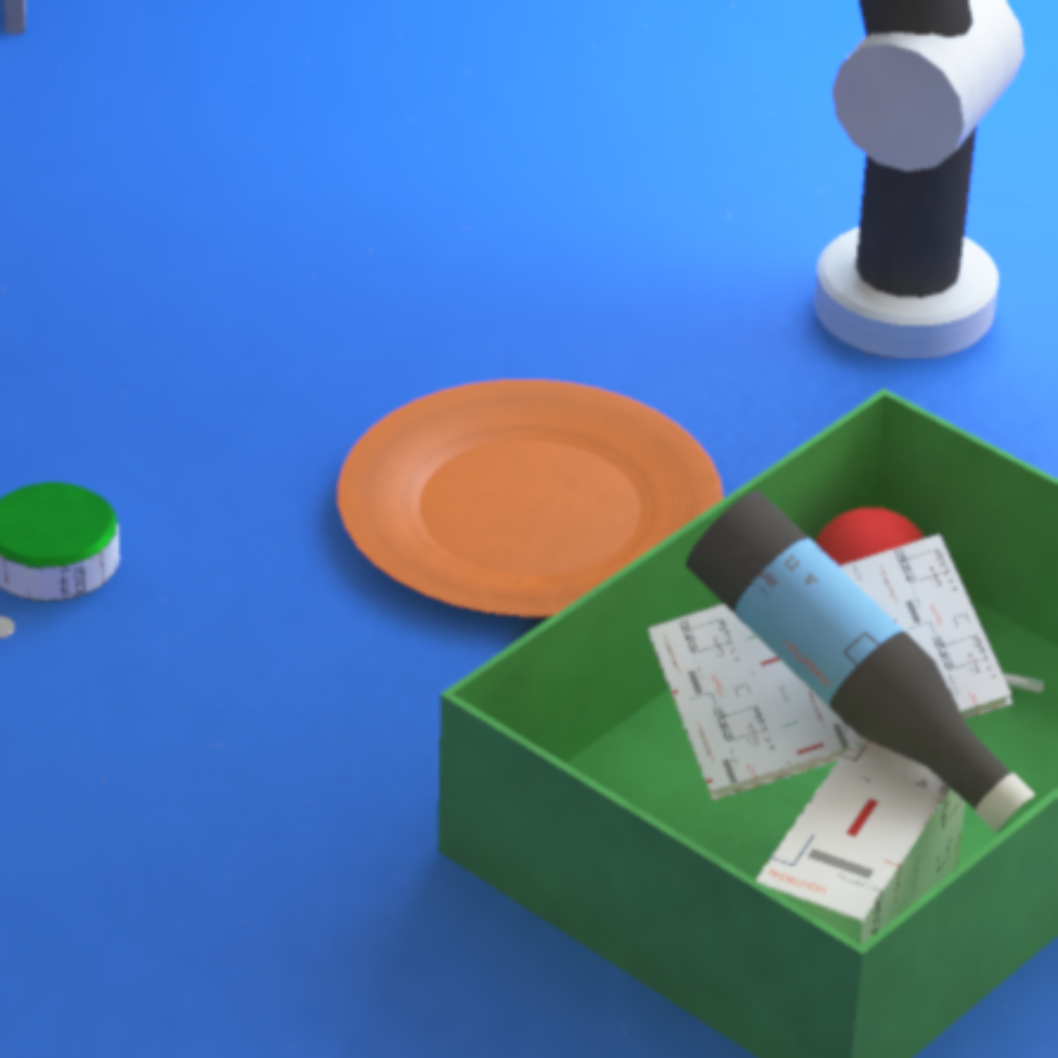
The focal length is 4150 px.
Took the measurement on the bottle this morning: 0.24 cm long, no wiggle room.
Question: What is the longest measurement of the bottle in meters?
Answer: That 0.24 cm doesn't fit this picture. I'd estimate 0.24 metres.

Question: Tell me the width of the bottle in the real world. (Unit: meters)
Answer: 0.06 metres

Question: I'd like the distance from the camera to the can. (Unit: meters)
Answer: 2.57 metres

